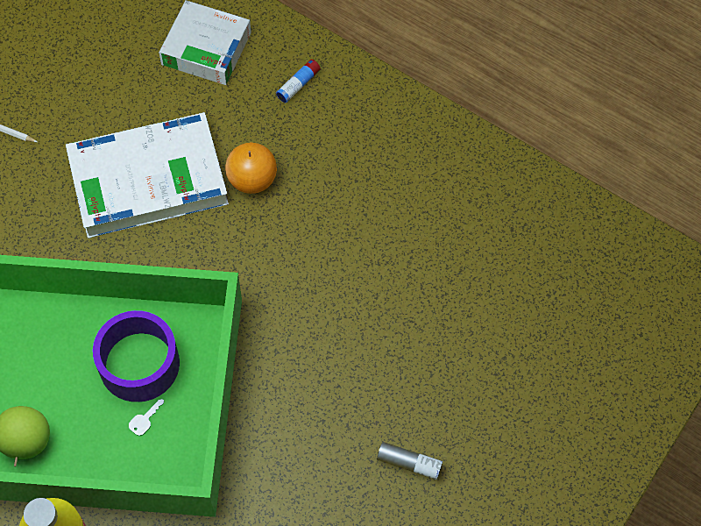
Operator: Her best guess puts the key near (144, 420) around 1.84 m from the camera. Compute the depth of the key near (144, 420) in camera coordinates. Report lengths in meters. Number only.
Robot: 1.52
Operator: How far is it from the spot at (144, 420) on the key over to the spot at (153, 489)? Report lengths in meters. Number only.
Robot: 0.12
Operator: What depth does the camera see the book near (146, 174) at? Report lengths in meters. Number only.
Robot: 1.63
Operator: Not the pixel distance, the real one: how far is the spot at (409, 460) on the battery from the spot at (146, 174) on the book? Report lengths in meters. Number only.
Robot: 0.47
